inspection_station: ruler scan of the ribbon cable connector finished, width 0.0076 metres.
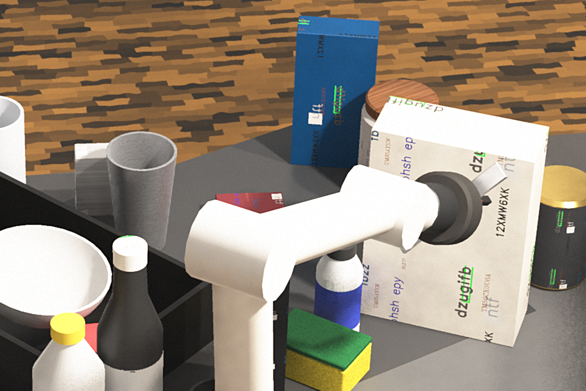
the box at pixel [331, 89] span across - 0.08 metres
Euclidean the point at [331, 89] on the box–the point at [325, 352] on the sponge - 0.38 metres
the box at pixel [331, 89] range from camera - 2.47 metres
